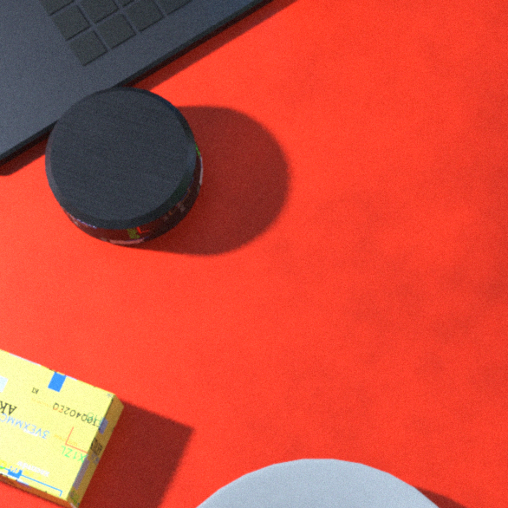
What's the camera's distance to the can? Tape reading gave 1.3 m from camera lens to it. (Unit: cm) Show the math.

Depth ≈ 130.0 cm (given)
Answer: 130.0 cm
